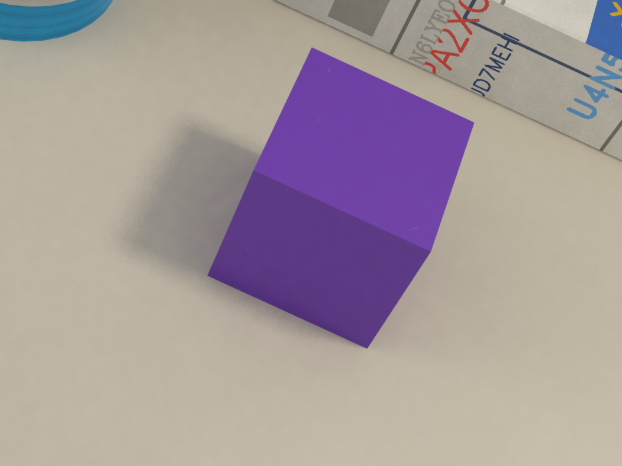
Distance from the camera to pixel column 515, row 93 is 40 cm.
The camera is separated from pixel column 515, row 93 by 40 cm.
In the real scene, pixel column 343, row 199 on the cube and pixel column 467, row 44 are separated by 10 cm, point to point.
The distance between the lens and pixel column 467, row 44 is 39 cm.
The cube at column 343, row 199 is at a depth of 31 cm.
